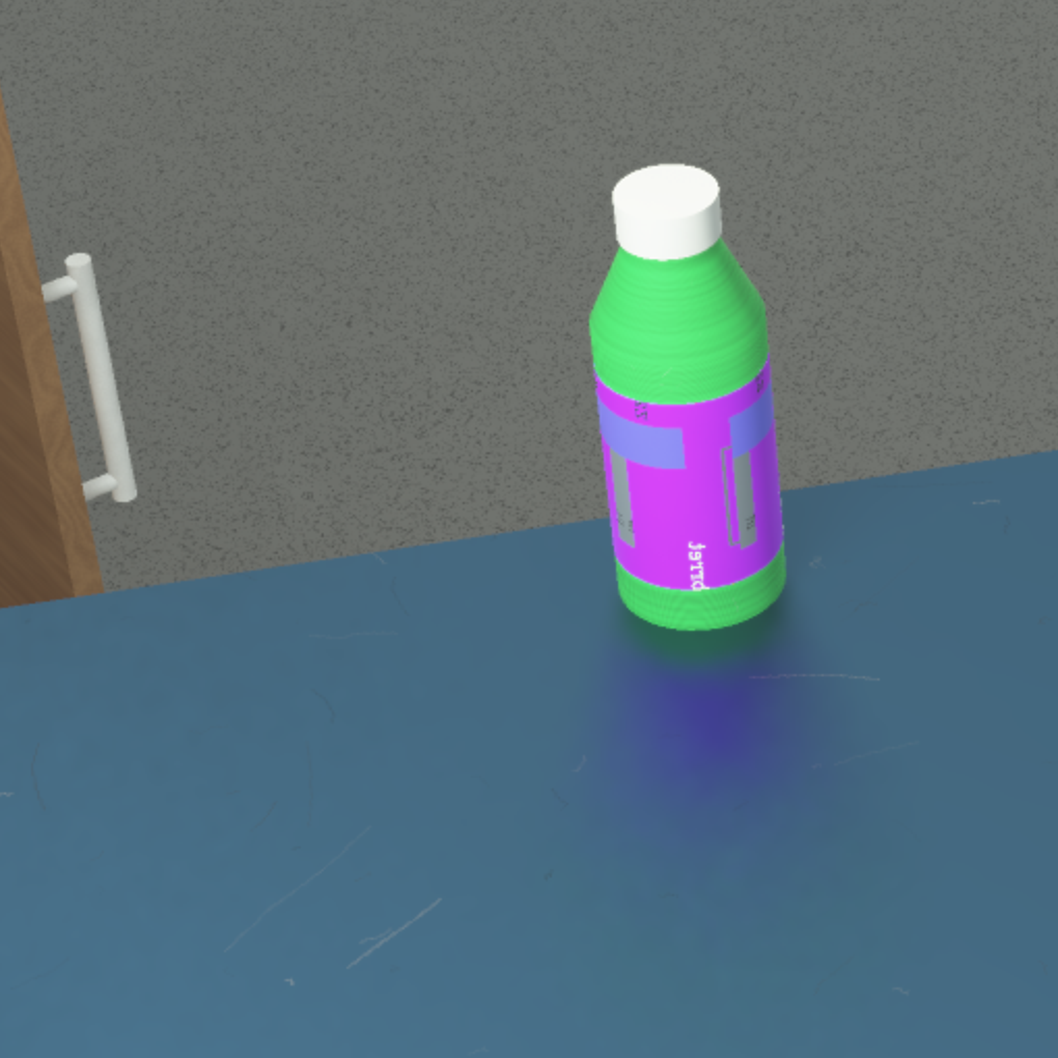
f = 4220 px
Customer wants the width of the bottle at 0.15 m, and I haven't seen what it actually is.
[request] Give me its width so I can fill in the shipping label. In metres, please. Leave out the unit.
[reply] 0.05
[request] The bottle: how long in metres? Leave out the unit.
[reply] 0.14
